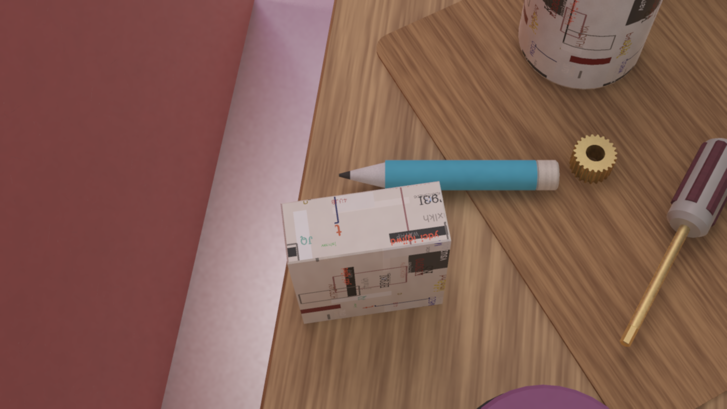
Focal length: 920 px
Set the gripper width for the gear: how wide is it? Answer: Around 23 millimeters across.
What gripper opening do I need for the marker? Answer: I'd say 16 millimeters.
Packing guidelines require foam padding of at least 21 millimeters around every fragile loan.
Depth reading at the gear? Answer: Maybe 519 millimeters.
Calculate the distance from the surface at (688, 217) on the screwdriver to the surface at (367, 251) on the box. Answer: 184 millimeters
